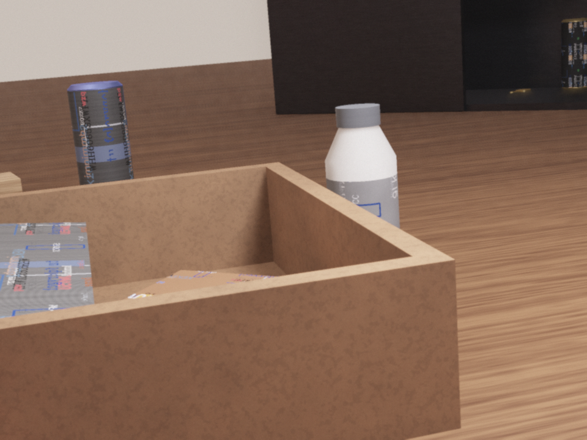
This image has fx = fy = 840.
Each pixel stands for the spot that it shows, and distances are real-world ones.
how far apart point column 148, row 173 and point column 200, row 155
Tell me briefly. Roughly 14 cm in a straight line.
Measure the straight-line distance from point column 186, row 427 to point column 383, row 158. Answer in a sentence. My estimate is 28 cm.
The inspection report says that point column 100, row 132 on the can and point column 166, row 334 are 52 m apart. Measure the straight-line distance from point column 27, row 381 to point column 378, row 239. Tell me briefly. Around 17 cm, point to point.
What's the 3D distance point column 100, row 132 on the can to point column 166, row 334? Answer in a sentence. I think there's been a mix-up: it looks like 52 cm, not 52 m.
